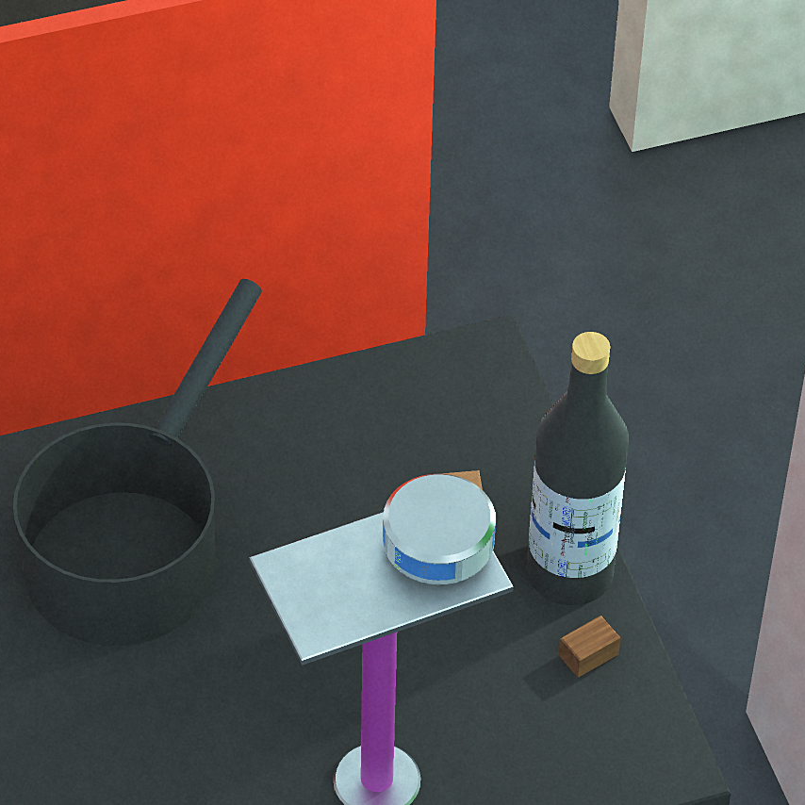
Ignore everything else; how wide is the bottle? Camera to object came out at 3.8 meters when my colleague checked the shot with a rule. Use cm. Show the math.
Distance = 380.0 cm (given)
Edges: (535, 464), (624, 472)
Span in pixels = √((624 − 535)² + (472 − 464)²) = 89 px
Focal length ≈ 3280 px
Real span = distance × span in pixels / focal length = 380.0 × 89 / 3280 = 10.3 cm
